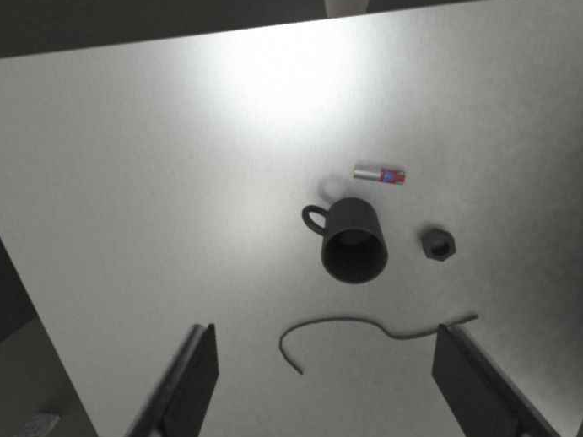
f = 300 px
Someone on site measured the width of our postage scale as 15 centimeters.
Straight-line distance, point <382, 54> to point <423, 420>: 63.4 centimeters.
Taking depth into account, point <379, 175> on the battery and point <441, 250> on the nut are 14.7 centimeters apart.
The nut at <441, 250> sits 41.7 centimeters from the camera.
